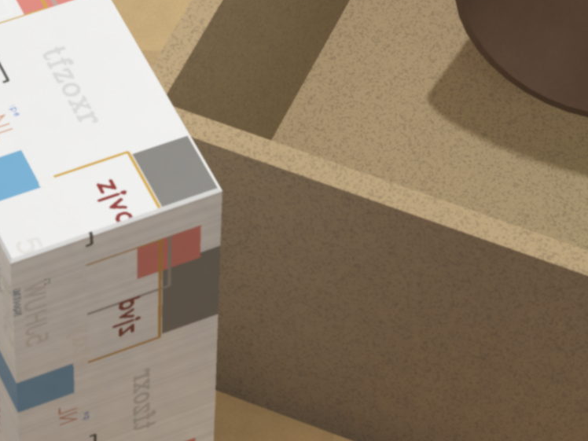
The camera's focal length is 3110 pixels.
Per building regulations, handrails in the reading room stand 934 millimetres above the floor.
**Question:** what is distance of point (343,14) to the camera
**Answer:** approximately 1081 millimetres

